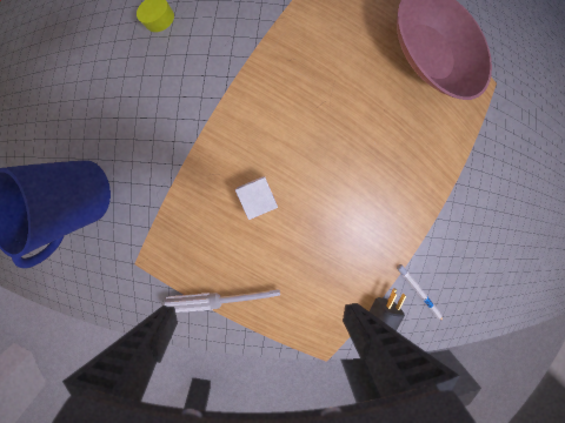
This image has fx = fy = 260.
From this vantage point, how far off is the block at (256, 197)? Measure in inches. About 8.5 in.
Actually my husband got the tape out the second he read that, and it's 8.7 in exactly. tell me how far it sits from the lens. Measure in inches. 8.7 in.
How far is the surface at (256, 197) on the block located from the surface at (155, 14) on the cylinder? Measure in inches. About 7.9 in.
